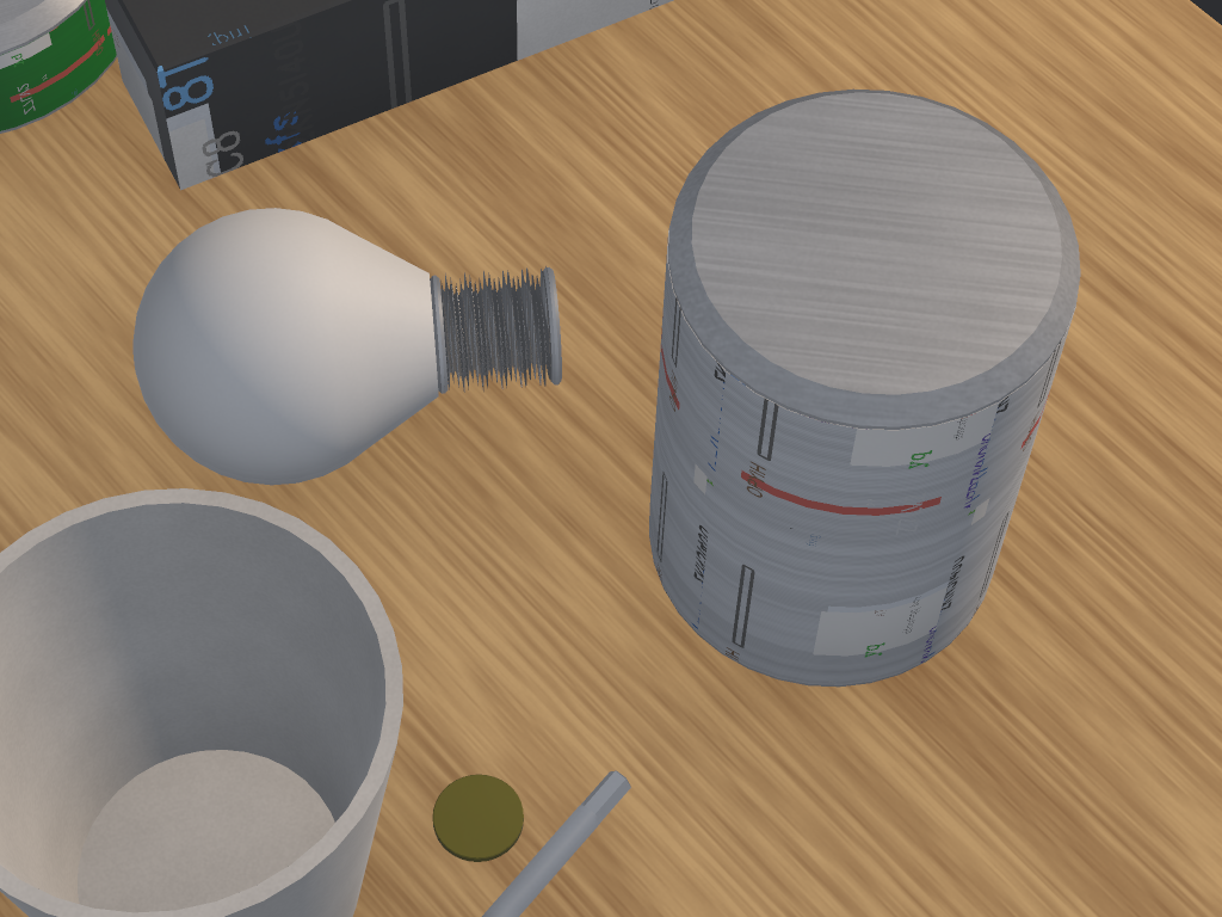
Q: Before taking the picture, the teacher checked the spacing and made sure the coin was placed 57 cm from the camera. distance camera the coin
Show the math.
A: Distance from the camera = 57.0 cm (your figure)
There's nothing to calculate: the depth is 57.0 cm.
